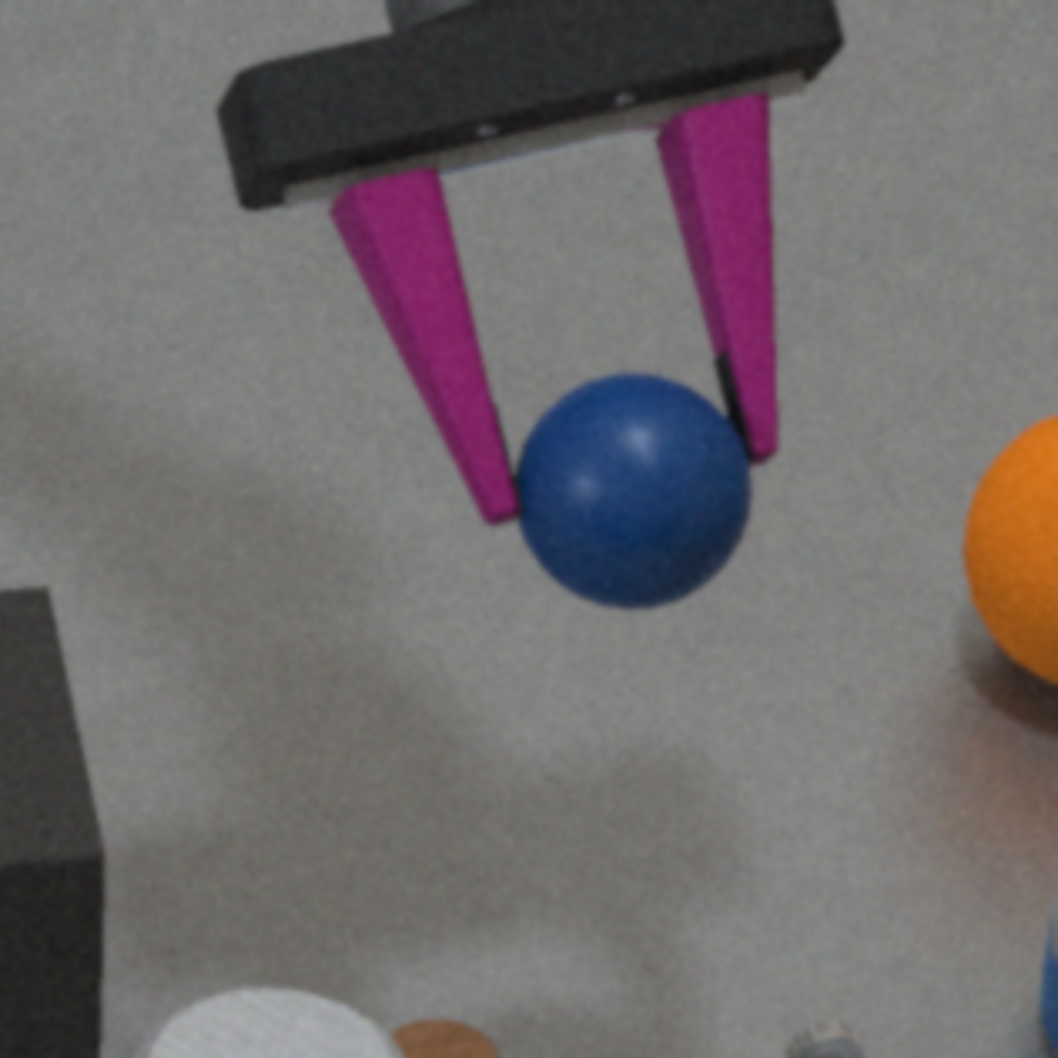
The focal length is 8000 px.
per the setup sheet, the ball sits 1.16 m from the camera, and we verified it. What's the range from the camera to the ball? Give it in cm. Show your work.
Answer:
Distance from the camera = 116.0 cm (from the question)
No estimate is needed, so the answer is 116.0 cm.
